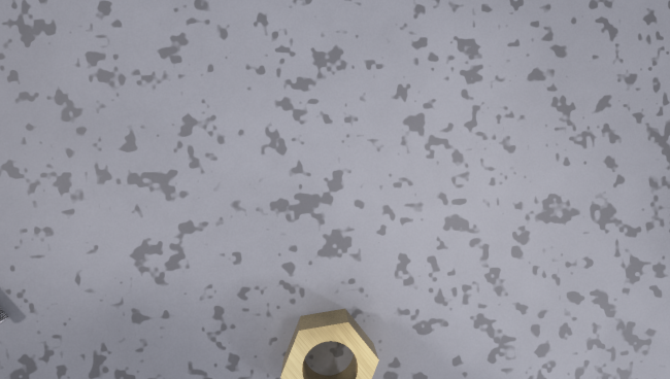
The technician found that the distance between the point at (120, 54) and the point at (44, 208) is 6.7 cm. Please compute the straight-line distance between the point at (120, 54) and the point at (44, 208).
6.7 cm.

